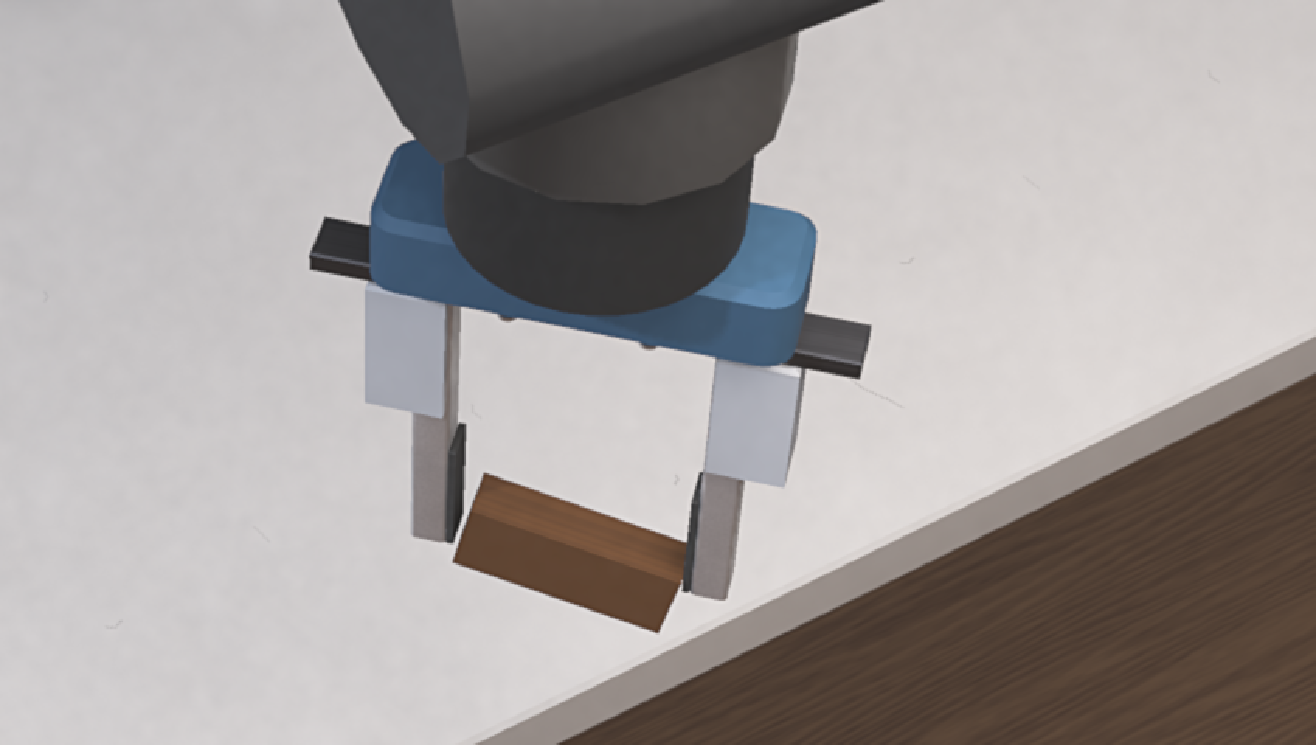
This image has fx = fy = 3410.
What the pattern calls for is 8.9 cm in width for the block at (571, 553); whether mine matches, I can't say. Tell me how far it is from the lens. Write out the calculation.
Physical span: about 2.5 cm
Endpoints: (557, 597), (588, 509)
Span in the image = sqrt((588 - 557)^2 + (597 - 509)^2) = 93 px
Distance = focal length * physical span / span in the image = 3410 * 2.5 / 93 = 91.7 cm
